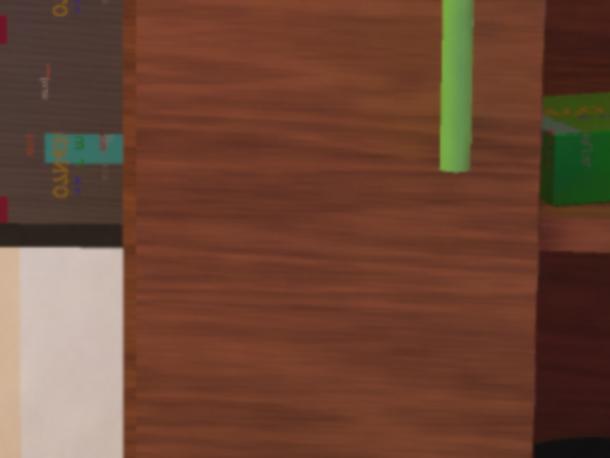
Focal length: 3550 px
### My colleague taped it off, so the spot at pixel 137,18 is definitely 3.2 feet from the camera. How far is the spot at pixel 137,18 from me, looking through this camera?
3.2 feet

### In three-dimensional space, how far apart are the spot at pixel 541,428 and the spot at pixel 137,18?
~0.8 feet

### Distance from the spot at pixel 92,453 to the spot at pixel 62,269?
~0.5 feet

